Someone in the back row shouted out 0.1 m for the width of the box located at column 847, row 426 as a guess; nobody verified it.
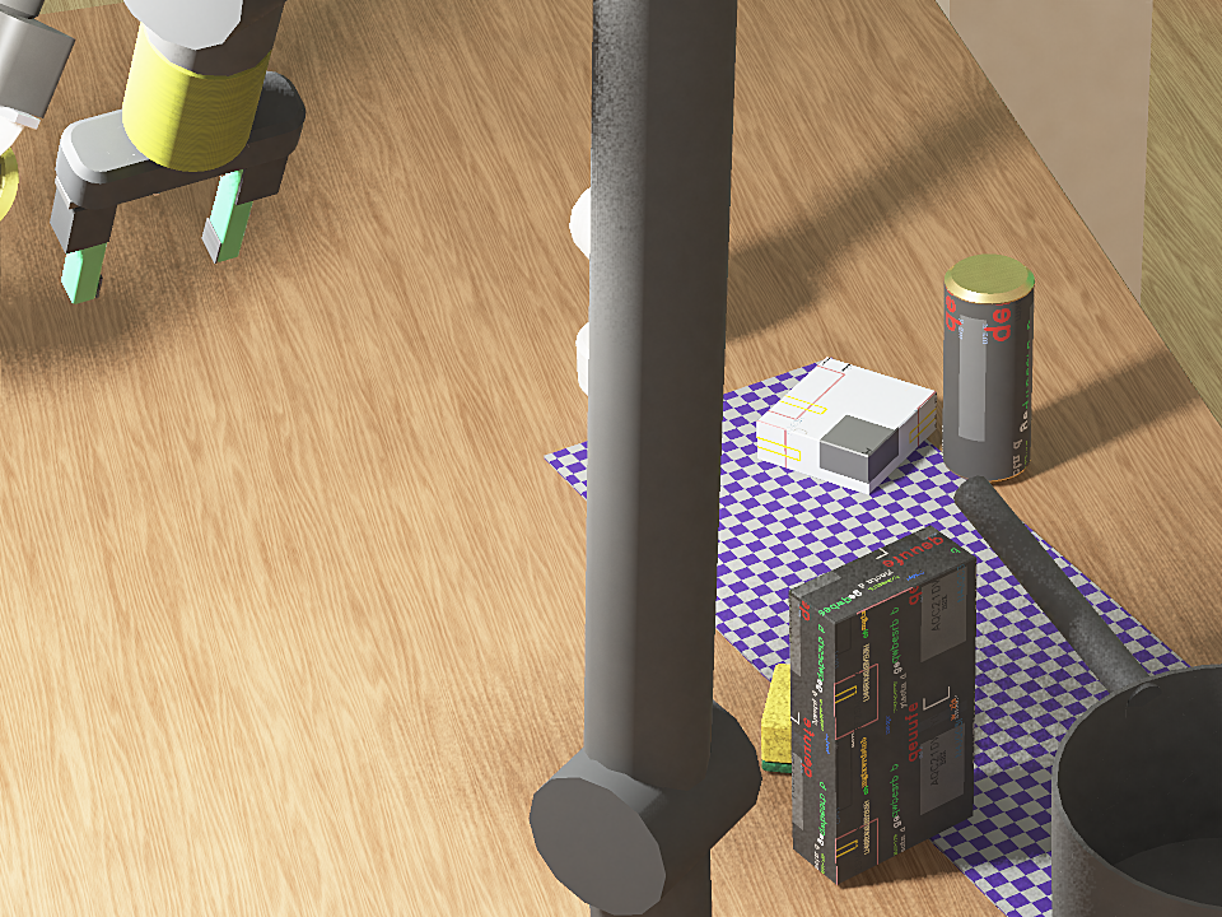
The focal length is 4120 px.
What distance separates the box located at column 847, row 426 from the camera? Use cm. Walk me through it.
True size ≈ 8.8 cm
Edges: (777, 404), (915, 447)
Apparent size = √((915 - 777)² + (447 - 404)²) = 145 px
Depth = focal length × true size / apparent size = 4120 × 8.8 / 145 = 250.0 cm
